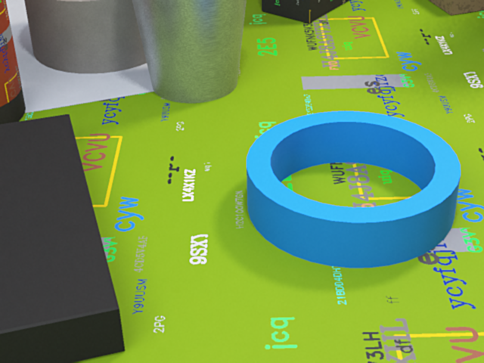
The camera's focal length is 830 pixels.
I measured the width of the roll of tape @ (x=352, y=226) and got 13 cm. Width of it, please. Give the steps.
Real span: about 13.0 cm (from the question)
Answer: 13.0 cm
